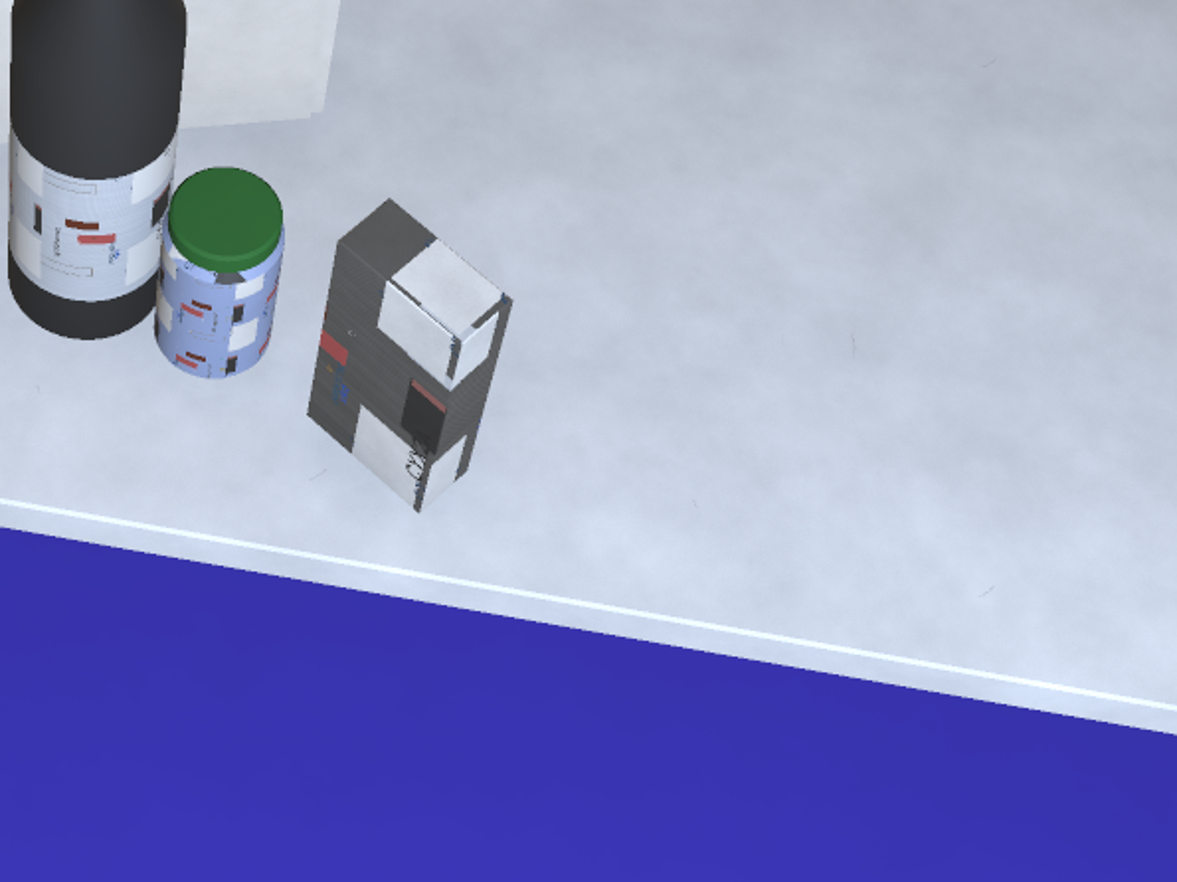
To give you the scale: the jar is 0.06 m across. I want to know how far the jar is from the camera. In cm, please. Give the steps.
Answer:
Actual size: about 6.0 cm, as given
Endpoints: (158, 265), (278, 279)
Size in the image = sqrt((278 - 158)^2 + (279 - 265)^2) = 121 px
Focal length: about 2910 px
Distance = focal length * actual size / size in the image = 2910 * 6.0 / 121 = 144.3 cm
